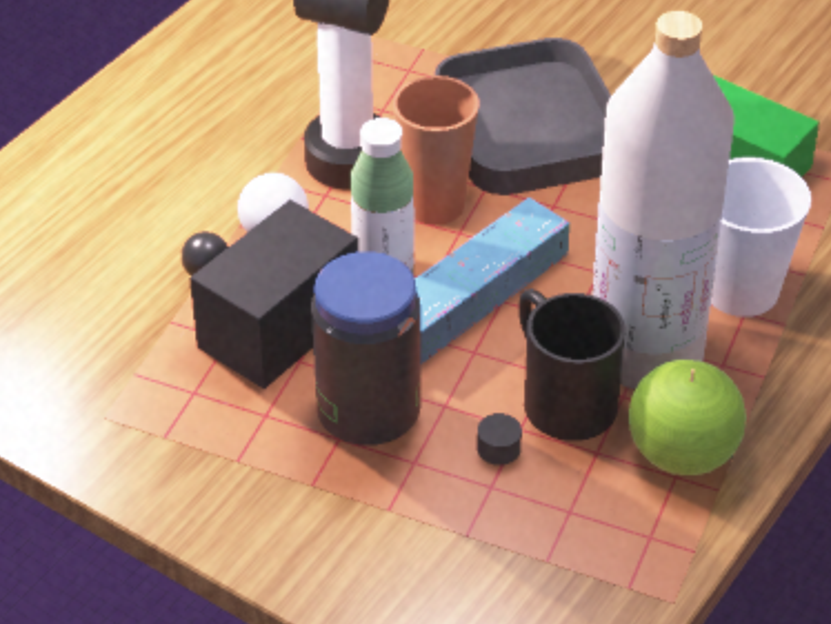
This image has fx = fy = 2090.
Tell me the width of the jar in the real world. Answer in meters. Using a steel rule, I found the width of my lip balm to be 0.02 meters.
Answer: 0.07 meters
